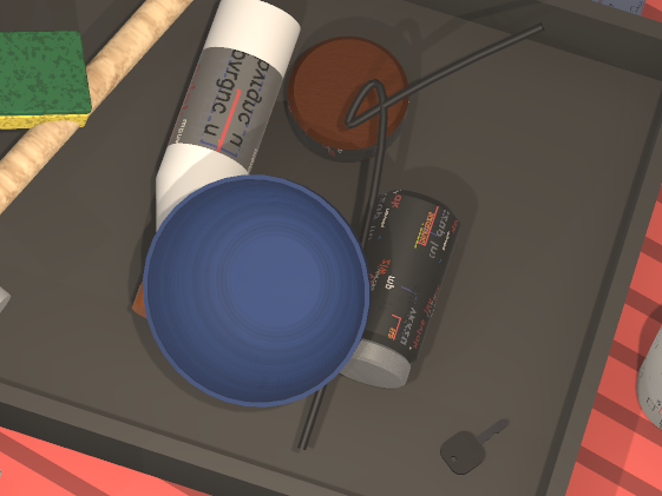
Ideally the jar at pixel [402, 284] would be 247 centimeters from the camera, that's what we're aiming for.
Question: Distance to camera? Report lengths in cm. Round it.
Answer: 197

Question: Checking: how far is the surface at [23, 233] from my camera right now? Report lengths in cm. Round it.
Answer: 204

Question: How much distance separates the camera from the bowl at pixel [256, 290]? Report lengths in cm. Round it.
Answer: 199

